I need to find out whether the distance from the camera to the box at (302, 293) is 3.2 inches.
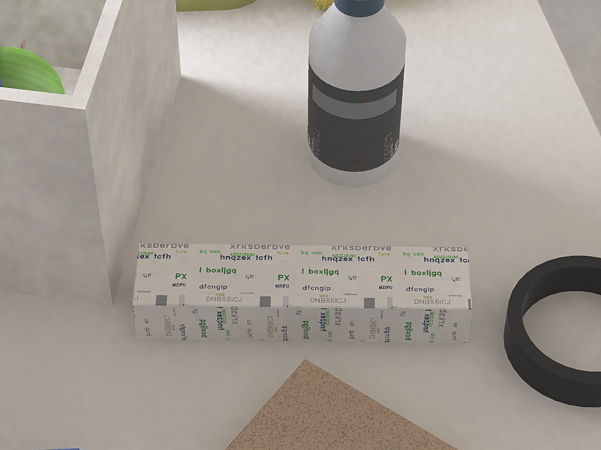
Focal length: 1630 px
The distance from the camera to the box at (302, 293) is 37 inches.
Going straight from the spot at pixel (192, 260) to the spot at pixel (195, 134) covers 5.5 inches.
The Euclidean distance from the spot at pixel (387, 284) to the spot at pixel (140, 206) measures 7 inches.
